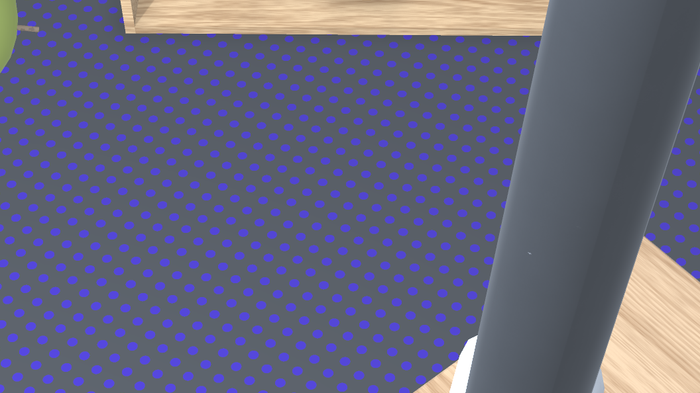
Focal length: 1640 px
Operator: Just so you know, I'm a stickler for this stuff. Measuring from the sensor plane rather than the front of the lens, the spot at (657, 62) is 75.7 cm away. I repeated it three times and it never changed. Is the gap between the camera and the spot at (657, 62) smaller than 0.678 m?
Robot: no
